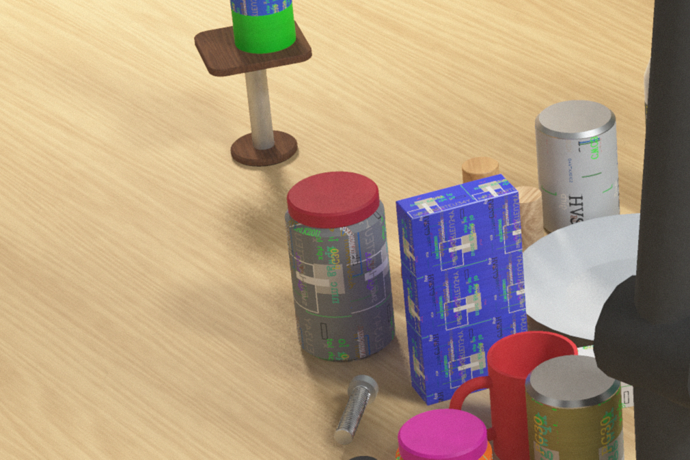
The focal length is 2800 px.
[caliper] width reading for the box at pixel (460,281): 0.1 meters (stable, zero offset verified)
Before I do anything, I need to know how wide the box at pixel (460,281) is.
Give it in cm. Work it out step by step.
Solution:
Real size = 10.0 cm (given)
No estimate is needed, so the answer is 10.0 cm.
